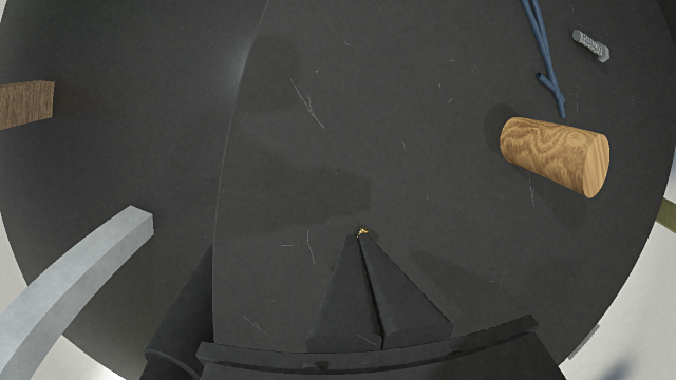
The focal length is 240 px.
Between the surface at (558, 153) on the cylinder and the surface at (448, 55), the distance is 9 centimetres.
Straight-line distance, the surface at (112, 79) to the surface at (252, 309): 141.6 centimetres.
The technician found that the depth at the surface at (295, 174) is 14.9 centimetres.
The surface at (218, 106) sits 89.5 centimetres from the camera.
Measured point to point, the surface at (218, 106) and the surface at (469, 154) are 100.9 centimetres apart.
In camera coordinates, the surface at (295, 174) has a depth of 14.9 centimetres.
